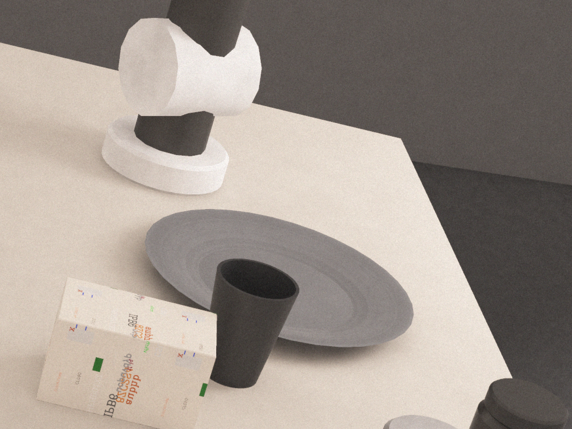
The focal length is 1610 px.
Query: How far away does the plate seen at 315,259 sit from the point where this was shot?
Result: Measured from the camera, the plate seen at 315,259 is 1621 mm away.
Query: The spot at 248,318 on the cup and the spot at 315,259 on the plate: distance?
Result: The vector from the spot at 248,318 on the cup to the spot at 315,259 on the plate has a length of 315 mm.
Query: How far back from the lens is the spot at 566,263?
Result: Along the camera's viewing axis, the spot at 566,263 is 4117 mm out.
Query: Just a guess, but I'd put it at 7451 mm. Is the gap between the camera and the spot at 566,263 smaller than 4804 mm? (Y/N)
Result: Y
